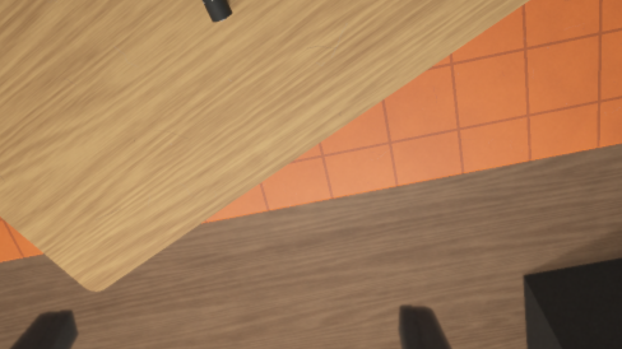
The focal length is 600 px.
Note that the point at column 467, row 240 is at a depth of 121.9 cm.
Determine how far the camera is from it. 121.9 cm.
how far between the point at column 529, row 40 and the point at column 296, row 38 ~11.8 cm.
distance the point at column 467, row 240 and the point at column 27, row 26 ~105.2 cm.
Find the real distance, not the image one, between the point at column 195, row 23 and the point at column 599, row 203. ~109.5 cm.
